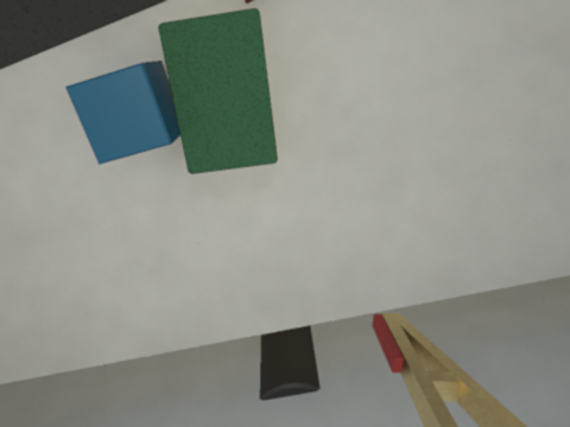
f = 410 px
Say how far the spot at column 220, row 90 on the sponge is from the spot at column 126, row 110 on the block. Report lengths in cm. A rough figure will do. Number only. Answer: 7
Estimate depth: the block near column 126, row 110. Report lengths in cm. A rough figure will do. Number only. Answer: 28
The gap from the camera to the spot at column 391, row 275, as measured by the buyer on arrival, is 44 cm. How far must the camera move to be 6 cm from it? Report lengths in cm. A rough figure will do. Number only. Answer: 38
